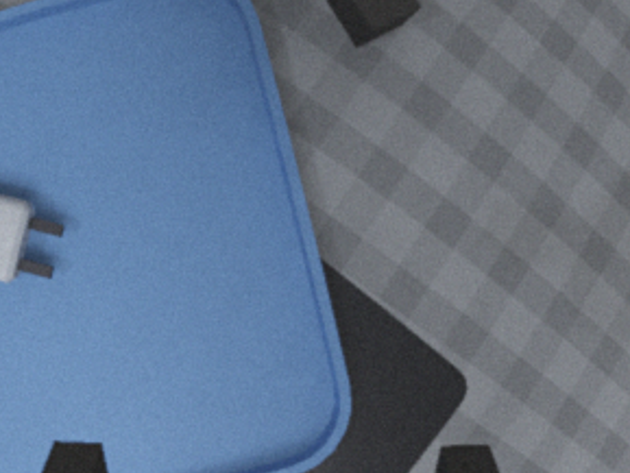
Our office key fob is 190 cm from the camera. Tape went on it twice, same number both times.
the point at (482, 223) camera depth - 37.4 cm
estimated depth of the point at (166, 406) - 33.1 cm
